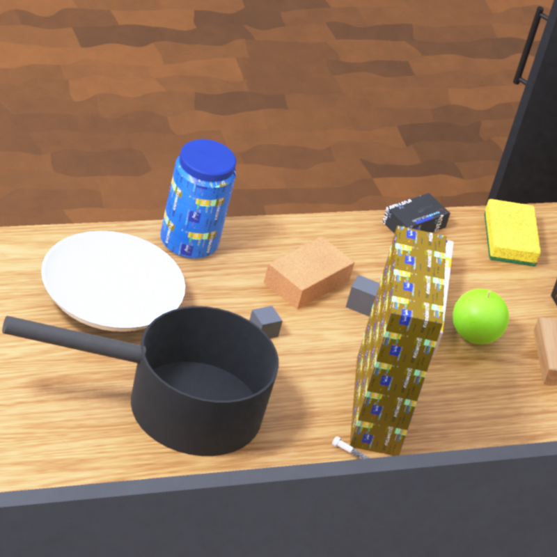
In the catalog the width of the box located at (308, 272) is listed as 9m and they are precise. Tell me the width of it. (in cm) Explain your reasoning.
9m can't be right, so I'll go by the picture.
Depth ≈ 308.8 cm
Edge pixels: (296, 249), (321, 295)
Span in the image = sqrt((321 - 296)^2 + (295 - 249)^2) = 52 px
Focal length ≈ 2320 px
True span = depth * span in the image / focal length = 308.8 * 52 / 2320 = 6.9 cm
